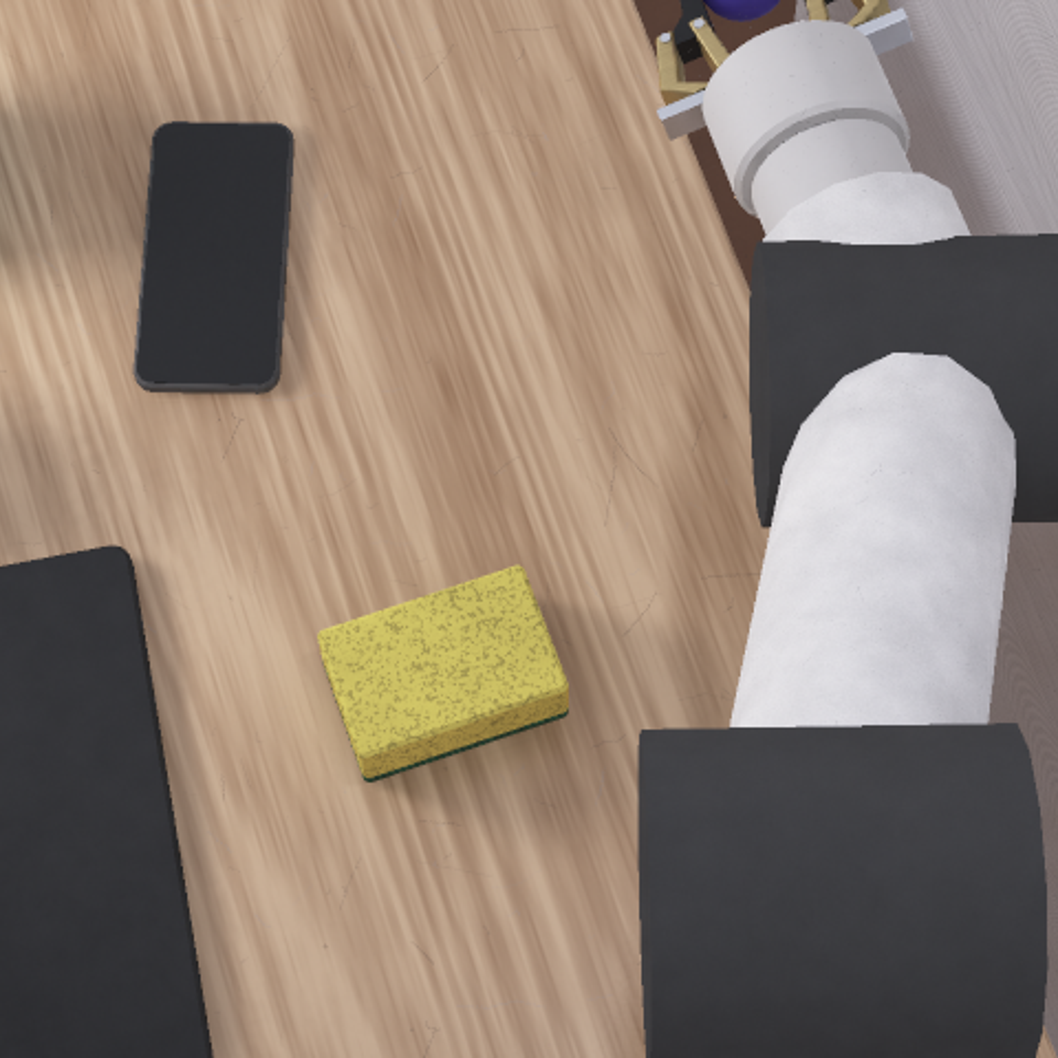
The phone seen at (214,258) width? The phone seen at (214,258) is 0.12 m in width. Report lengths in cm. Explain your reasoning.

True size = 12.0 cm (your figure)
So the width is 12.0 cm.
